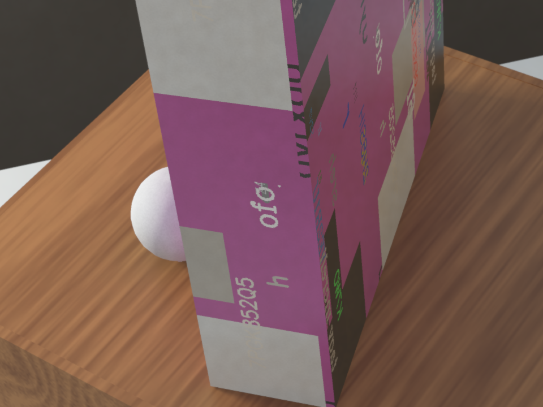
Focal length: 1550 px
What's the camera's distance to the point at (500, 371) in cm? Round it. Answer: 64 centimetres
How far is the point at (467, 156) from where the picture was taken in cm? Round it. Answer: 73 centimetres
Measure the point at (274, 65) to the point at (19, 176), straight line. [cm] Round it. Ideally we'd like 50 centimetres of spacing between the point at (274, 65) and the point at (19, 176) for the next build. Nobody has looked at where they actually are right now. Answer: 71 centimetres
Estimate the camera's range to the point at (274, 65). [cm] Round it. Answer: 51 centimetres
